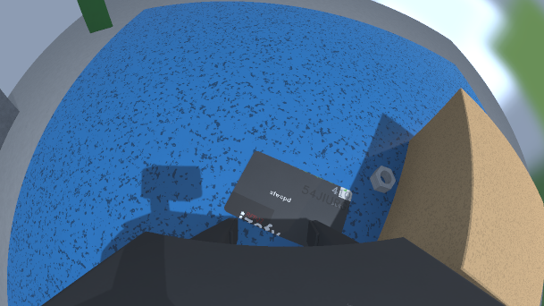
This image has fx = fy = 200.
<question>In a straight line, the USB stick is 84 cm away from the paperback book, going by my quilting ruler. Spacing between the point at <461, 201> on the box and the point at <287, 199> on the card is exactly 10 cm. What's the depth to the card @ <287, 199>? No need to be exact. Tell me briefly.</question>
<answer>The depth is 13 cm.</answer>
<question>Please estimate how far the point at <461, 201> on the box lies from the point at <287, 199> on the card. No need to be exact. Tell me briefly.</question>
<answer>Straight line: 10 cm.</answer>
